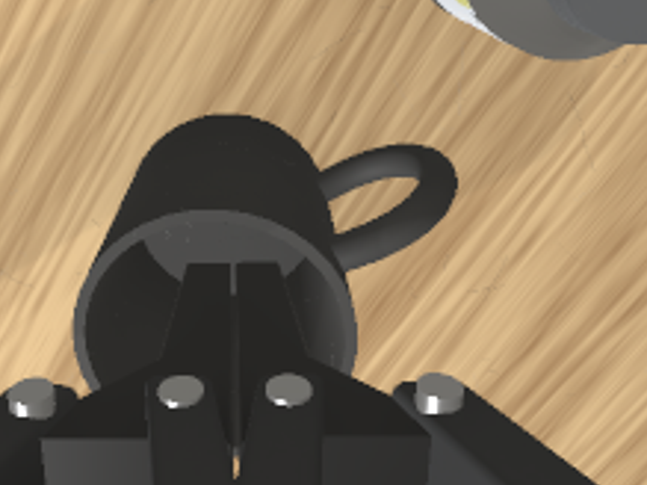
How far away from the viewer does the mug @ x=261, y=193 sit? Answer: about 179 millimeters
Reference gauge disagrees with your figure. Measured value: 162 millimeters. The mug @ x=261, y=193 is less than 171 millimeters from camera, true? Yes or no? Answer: yes
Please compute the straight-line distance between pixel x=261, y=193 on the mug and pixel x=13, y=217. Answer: about 107 millimeters
